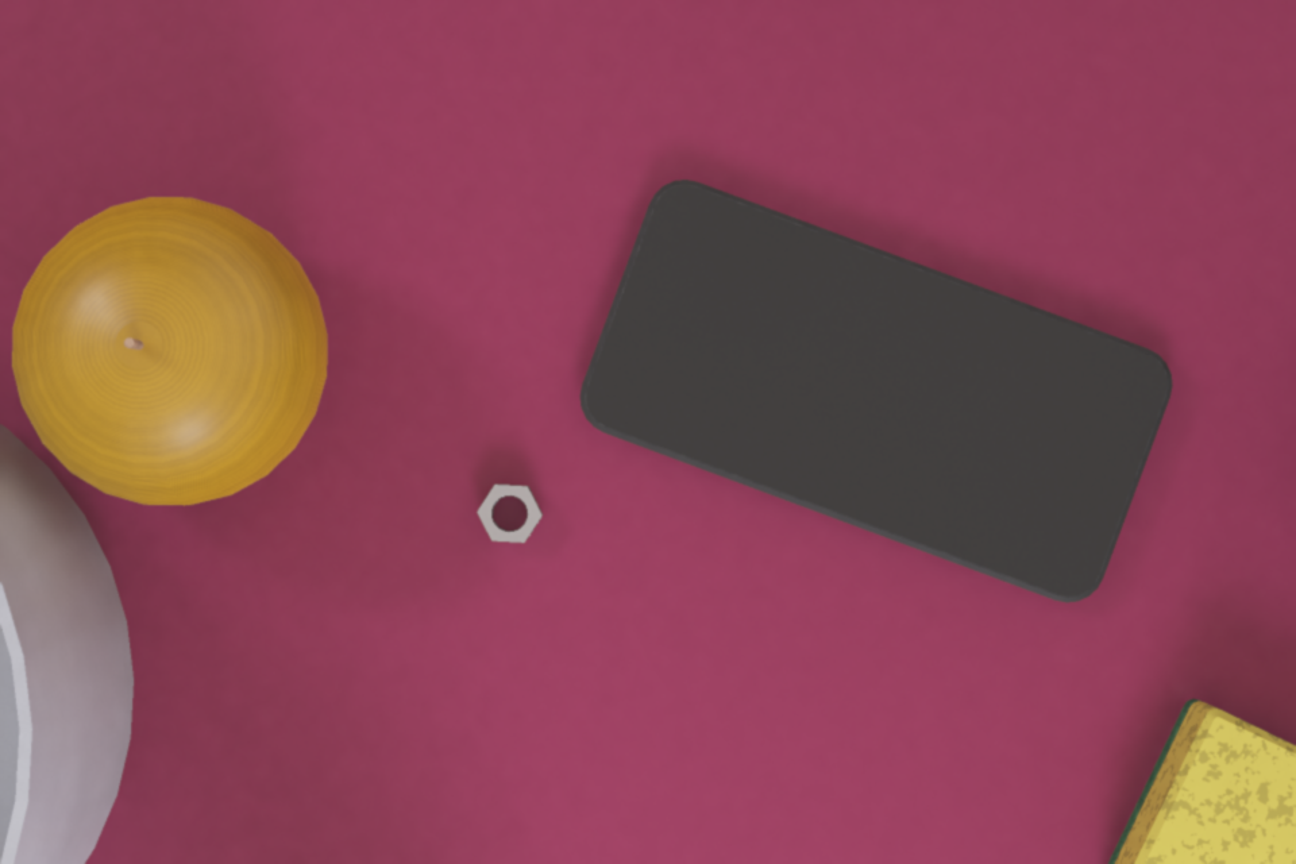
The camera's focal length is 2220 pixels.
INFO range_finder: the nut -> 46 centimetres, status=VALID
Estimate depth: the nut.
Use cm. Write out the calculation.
Depth ≈ 46.0 cm (given)
No estimate is needed, so the answer is 46.0 cm.
